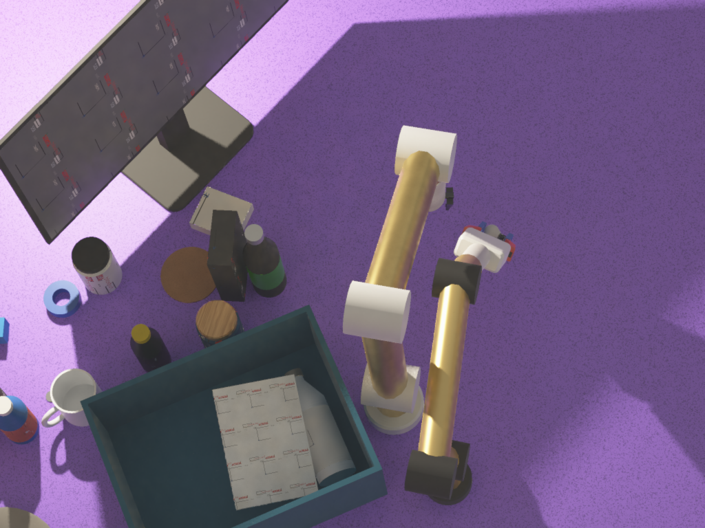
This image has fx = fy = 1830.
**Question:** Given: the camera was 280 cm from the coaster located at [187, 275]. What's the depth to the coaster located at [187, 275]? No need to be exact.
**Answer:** 280 cm

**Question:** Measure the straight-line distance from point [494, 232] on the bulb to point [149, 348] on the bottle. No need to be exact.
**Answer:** 53 cm

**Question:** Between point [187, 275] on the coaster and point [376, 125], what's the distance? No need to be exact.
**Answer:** 38 cm

